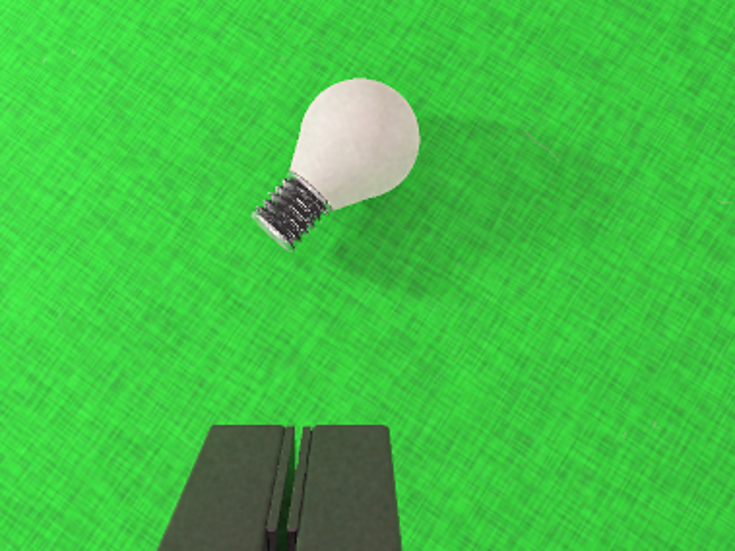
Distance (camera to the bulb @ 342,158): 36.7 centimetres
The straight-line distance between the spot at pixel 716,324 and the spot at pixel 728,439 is 4.4 centimetres.
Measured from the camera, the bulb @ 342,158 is 36.7 centimetres away.
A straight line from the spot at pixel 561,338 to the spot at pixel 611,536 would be 7.7 centimetres long.
